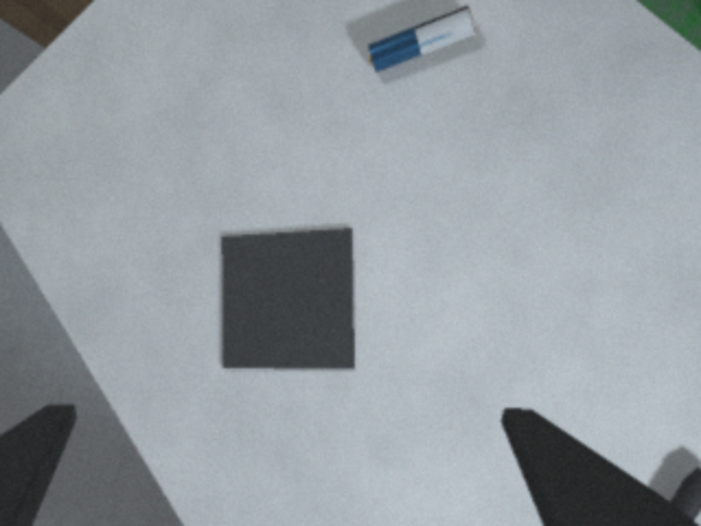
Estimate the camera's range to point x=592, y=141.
~32.1 cm

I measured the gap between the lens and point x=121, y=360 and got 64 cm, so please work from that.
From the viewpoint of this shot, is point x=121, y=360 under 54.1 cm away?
no

